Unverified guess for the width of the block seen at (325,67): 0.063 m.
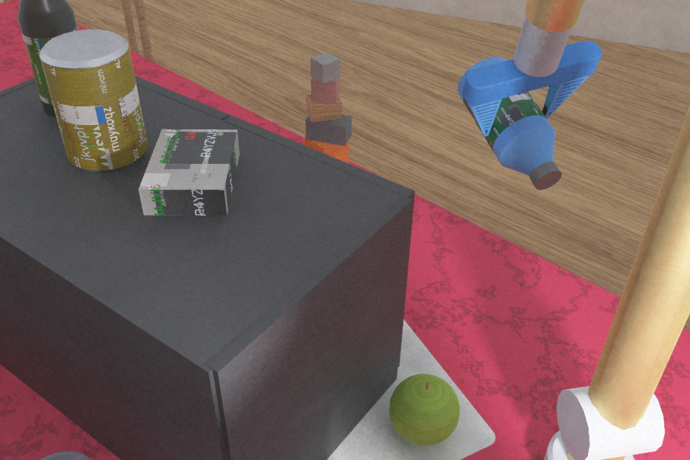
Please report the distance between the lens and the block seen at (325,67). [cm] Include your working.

True size ≈ 4.1 cm
Edges: (310, 67), (339, 67)
Size in pixels = 339 - 310 = 29 px
Focal length ≈ 710 px
Depth = focal length × true size / size in pixels = 710 × 4.1 / 29 = 100.4 cm
